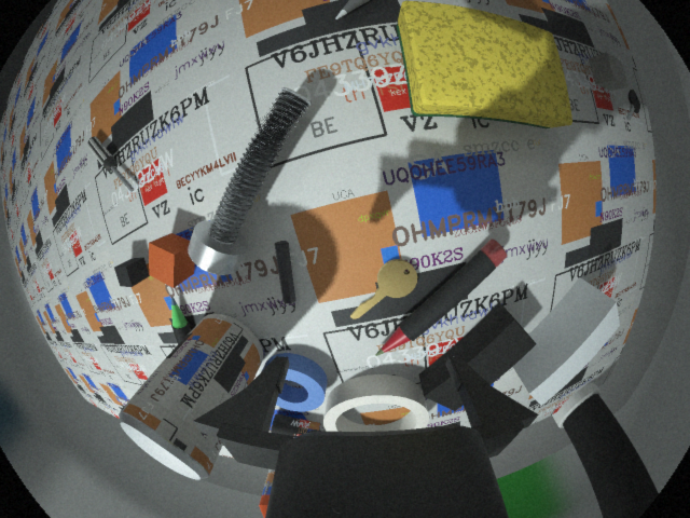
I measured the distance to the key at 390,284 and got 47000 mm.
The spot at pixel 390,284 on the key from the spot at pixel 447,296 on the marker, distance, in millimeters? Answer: Roughly 39 mm.
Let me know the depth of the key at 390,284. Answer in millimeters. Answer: It looks closer to 161 mm, so I'd double-check that 47000 mm.
